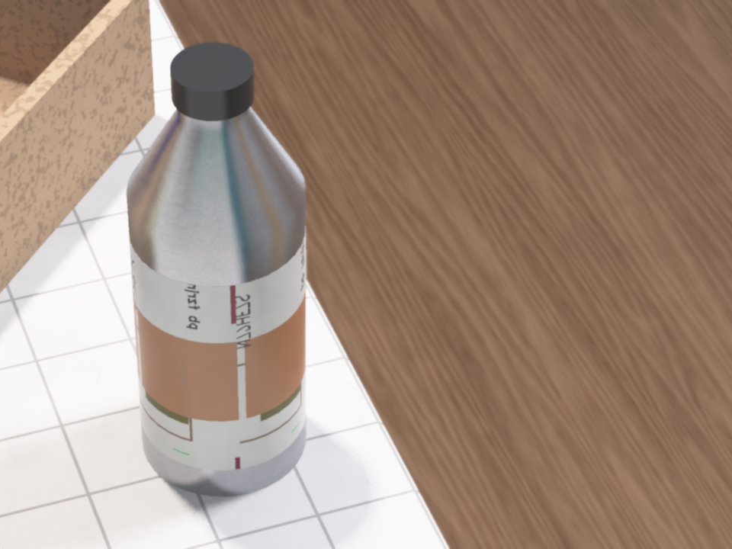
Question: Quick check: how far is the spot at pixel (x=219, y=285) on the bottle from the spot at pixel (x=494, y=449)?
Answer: 1334 mm

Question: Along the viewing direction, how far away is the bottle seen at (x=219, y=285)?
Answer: 893 mm

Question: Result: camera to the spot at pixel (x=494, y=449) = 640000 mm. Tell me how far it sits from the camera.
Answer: About 2208 mm, going by the photo. Is 640000 mm a typo?

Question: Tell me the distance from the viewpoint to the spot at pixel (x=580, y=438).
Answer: 2220 mm

